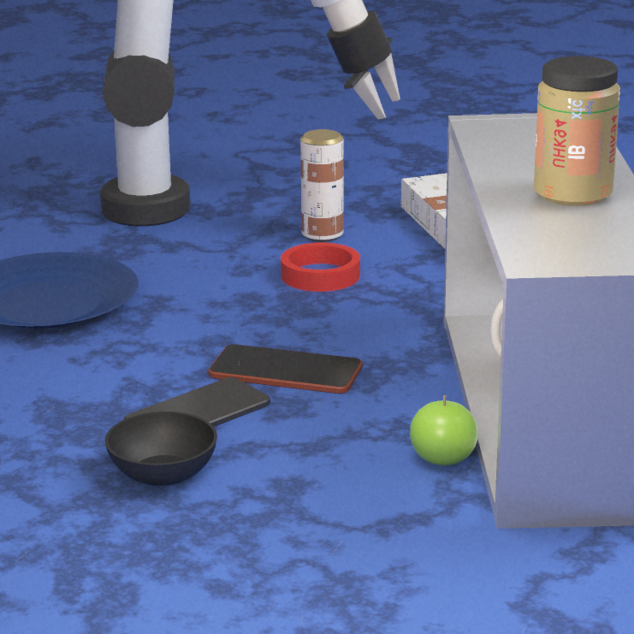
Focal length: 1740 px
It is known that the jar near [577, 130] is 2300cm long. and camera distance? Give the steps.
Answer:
2300cm can't be right, so I'll go by the picture.
Actual size ≈ 13.5 cm
Edge pixels: (572, 204), (581, 56)
Size in the image = √((581 - 572)² + (204 - 56)²) = 148 px
Distance from the camera = focal length · actual size / size in the image = 1740 · 13.5 / 148 = 158.7 cm
